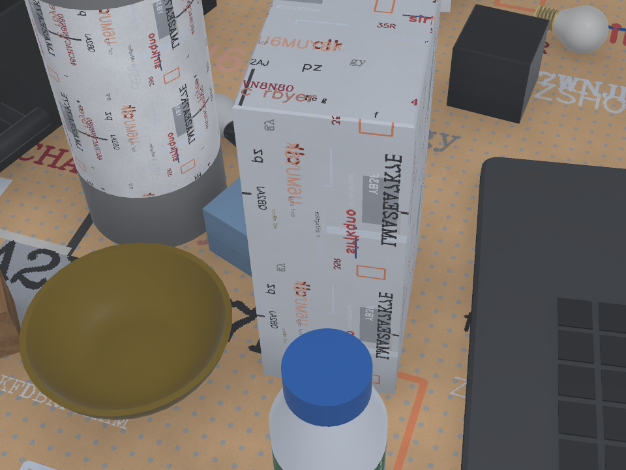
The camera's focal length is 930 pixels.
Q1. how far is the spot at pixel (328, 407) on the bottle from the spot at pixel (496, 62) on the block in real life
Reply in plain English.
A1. Somewhere around 0.287 m.

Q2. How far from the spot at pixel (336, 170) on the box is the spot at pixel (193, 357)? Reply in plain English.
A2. It's about 0.152 m.

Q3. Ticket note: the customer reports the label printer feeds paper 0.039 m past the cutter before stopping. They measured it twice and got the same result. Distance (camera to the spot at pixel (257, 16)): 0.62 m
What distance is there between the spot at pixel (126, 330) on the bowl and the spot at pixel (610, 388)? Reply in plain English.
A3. It comes to 0.227 m.

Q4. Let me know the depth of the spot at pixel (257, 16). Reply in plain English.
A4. The camera is 0.62 m from the spot at pixel (257, 16).

